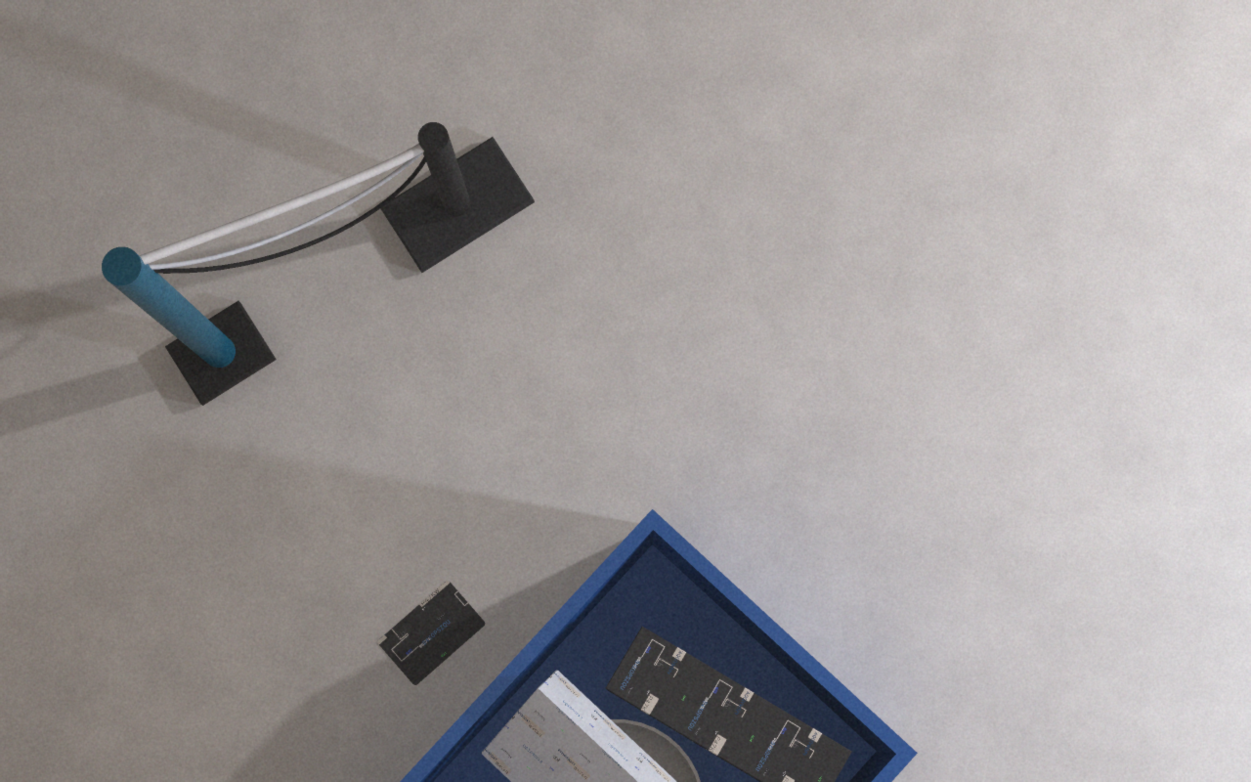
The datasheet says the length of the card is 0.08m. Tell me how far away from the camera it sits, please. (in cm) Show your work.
Physical size = 8.0 cm (as stated)
Endpoints: (396, 663), (466, 601)
Apparent size = √((466 - 396)² + (663 - 601)²) = 94 px
Focal length ≈ 2330 px
Distance from the camera = focal length × physical size / apparent size = 2330 × 8.0 / 94 = 198.3 cm
